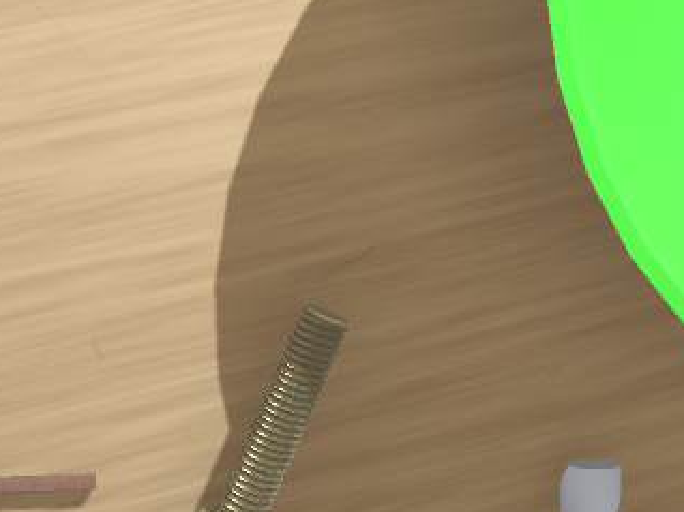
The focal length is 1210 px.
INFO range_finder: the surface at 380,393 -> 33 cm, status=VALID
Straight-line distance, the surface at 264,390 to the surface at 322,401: 1.6 cm.
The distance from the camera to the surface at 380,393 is 33 cm.
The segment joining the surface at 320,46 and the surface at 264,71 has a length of 1.6 cm.
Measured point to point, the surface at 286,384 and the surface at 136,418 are 4.2 cm apart.
